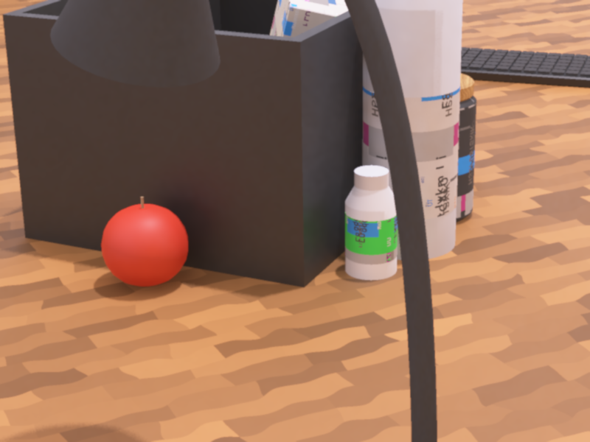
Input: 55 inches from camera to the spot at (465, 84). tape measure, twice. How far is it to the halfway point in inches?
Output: It works out to 27.5 inches.
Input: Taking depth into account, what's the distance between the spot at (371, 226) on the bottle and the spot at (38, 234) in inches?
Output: It comes to 15.3 inches.
